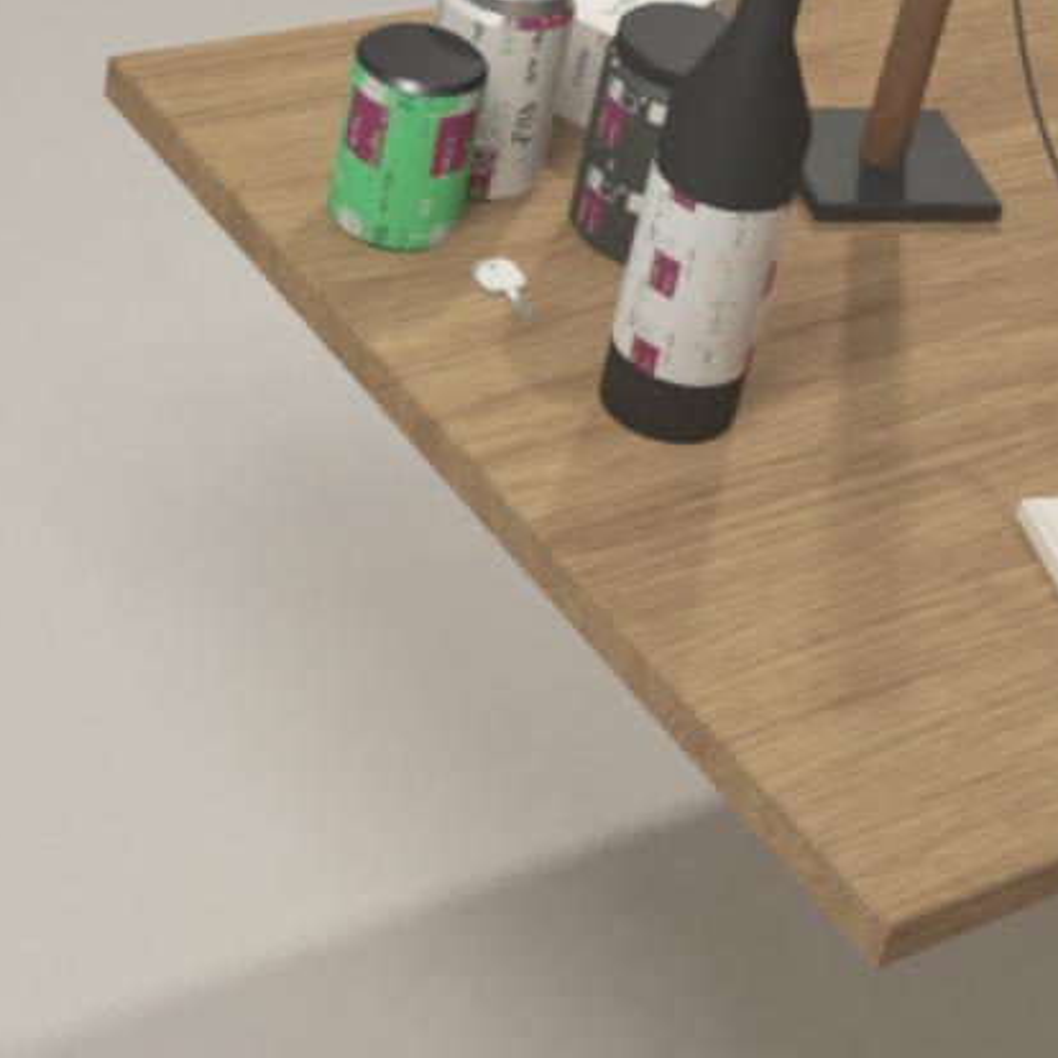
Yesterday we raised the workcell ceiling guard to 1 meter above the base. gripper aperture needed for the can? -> The true width of the can is 0.07 meters.
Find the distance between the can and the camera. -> Along the camera's viewing axis, the can is 1.75 meters out.
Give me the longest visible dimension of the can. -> Along its longest axis, the can measures 0.13 meters.
